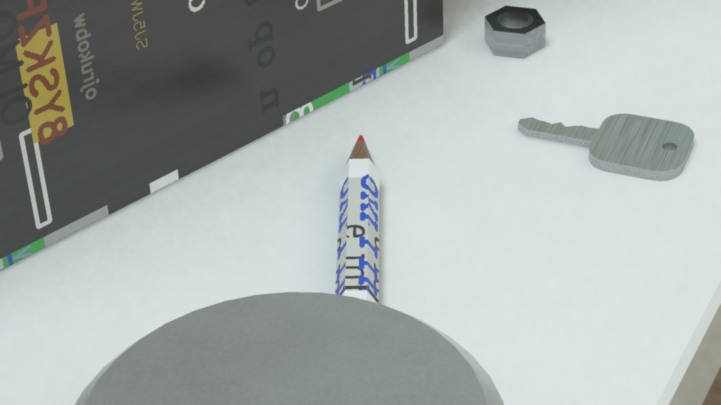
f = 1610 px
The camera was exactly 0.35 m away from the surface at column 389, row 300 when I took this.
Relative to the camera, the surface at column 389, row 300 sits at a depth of 0.35 m.
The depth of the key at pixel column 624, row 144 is 0.39 m.
